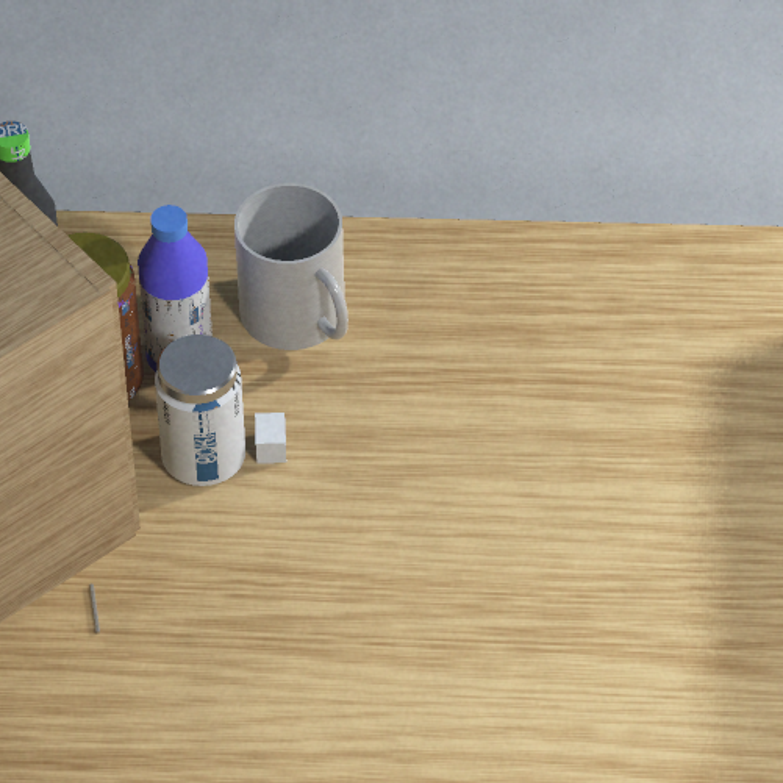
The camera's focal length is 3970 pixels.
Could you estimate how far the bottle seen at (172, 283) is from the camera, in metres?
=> 3.29 m
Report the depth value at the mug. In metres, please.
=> 3.31 m
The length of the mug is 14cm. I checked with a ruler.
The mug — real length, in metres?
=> 0.14 m
